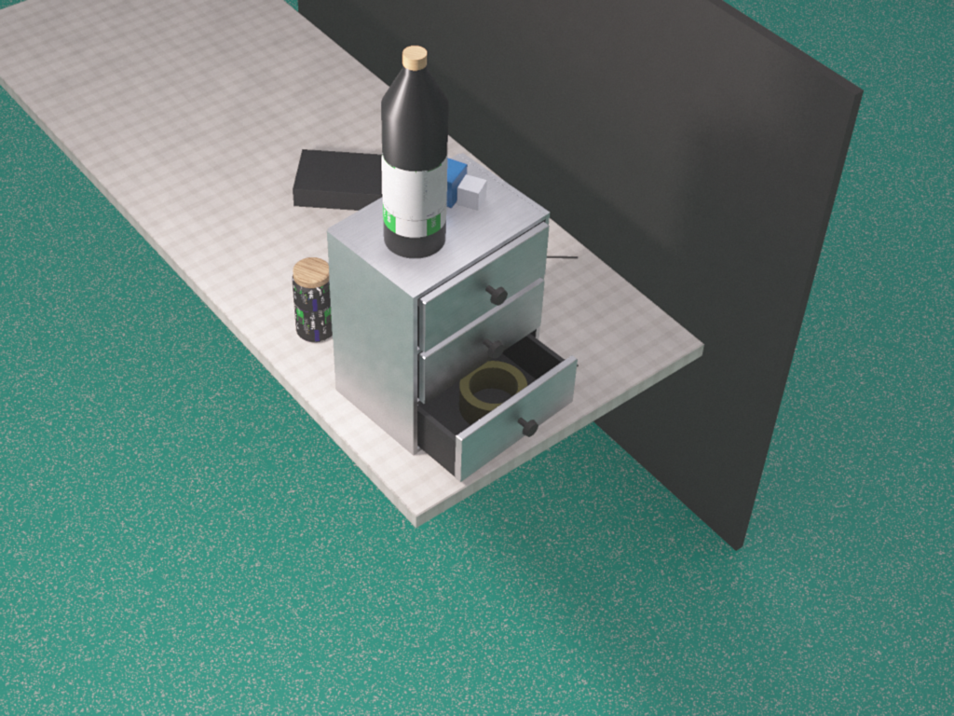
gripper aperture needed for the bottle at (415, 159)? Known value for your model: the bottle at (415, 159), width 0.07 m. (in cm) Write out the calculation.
Real size ≈ 7.0 cm (from the question)
There's nothing to calculate: the width is 7.0 cm.
